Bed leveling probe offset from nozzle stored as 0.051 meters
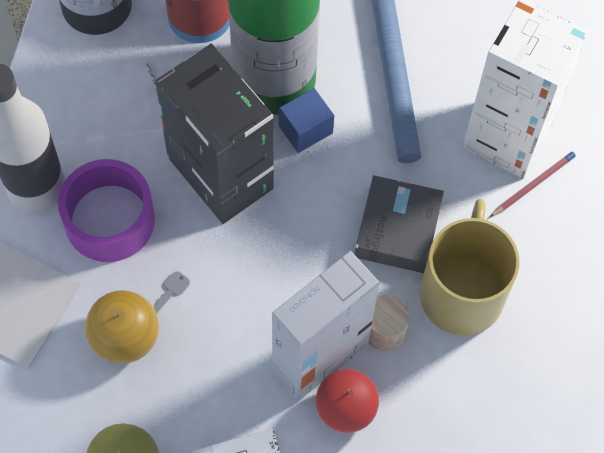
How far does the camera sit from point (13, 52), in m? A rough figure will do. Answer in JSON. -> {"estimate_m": 2.4}
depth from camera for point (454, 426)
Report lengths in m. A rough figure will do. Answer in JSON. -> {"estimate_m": 1.4}
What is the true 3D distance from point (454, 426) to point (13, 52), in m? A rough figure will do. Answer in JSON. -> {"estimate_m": 1.3}
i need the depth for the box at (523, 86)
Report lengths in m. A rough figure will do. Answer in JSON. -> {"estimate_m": 1.4}
